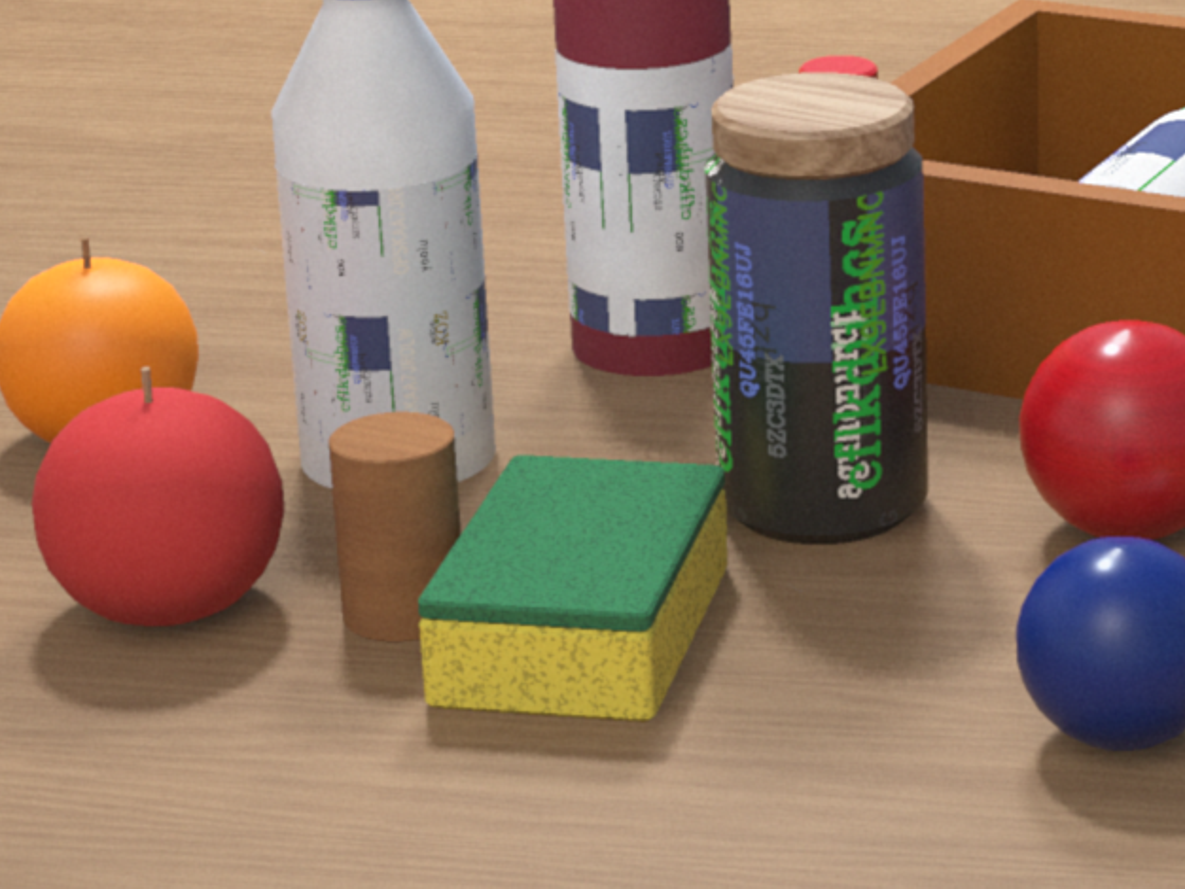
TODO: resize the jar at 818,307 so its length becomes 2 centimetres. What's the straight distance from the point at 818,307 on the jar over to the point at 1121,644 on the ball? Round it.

about 17 centimetres

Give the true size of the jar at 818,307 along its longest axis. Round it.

about 14 centimetres

